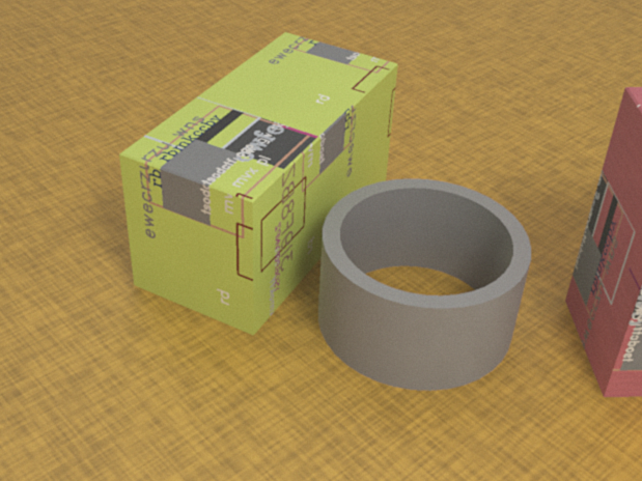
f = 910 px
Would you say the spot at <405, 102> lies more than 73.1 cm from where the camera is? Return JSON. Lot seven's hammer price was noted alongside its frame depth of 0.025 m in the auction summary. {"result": false}
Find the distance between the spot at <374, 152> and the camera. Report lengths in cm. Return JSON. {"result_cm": 47.7}
